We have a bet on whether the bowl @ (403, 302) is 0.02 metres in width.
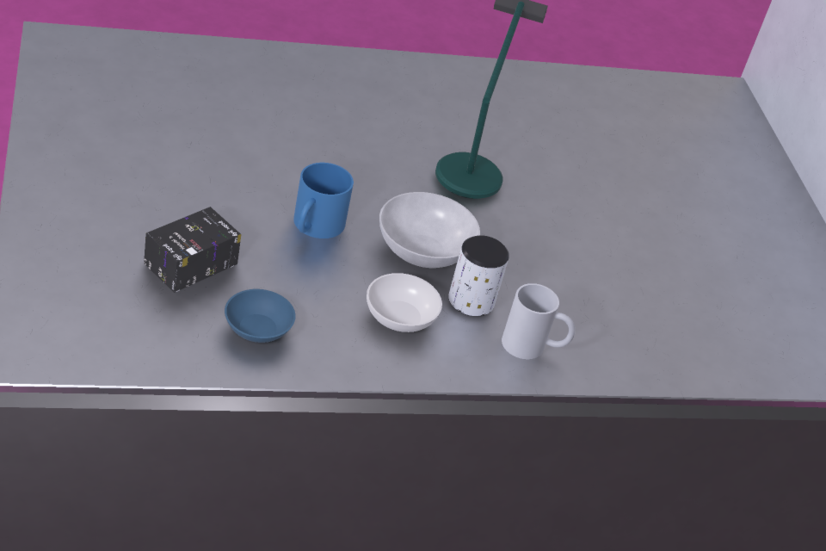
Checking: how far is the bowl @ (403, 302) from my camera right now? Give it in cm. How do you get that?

Physical size ≈ 11.3 cm
Edges: (369, 285), (435, 318)
Size in the image = √((435 - 369)² + (318 - 285)²) = 74 px
Focal length ≈ 1350 px
Distance from the camera = focal length · physical size / size in the image = 1350 · 11.3 / 74 = 206.1 cm
